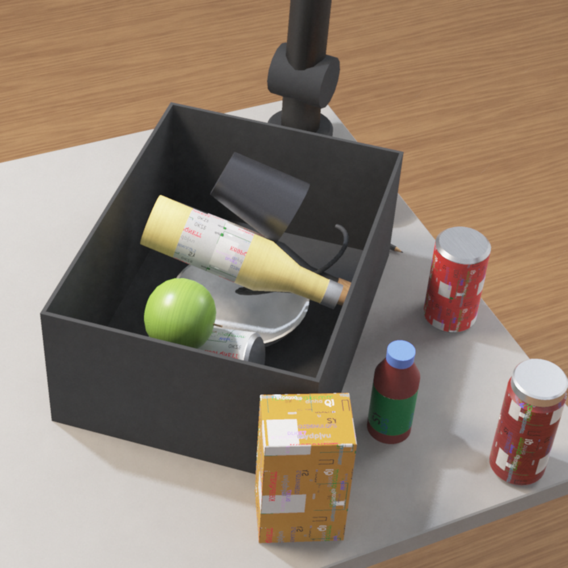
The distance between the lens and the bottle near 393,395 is 1.4 m.
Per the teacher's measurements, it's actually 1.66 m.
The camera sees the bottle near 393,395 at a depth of 1.66 m.
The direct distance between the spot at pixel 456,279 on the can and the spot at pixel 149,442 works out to 0.48 m.
